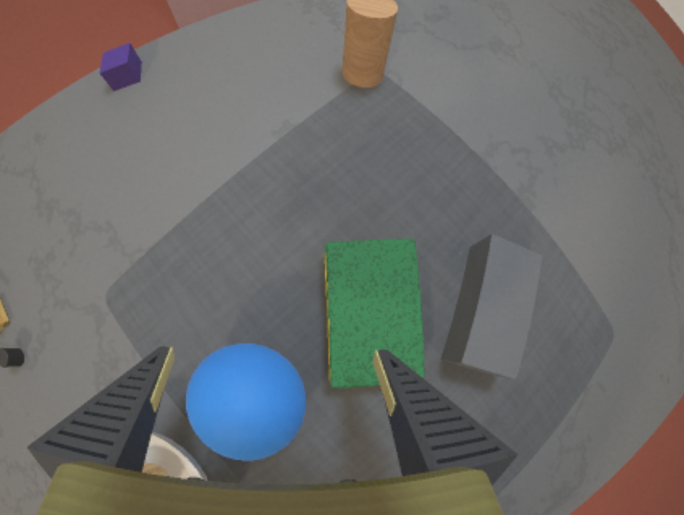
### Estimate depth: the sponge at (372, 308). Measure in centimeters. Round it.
Approximately 20 centimetres

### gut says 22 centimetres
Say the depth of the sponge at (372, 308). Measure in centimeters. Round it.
Approximately 20 centimetres

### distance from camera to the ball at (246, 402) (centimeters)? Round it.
Approximately 14 centimetres

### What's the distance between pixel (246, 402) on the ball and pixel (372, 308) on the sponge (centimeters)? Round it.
Approximately 9 centimetres

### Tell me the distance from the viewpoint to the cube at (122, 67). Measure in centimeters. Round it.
Approximately 22 centimetres

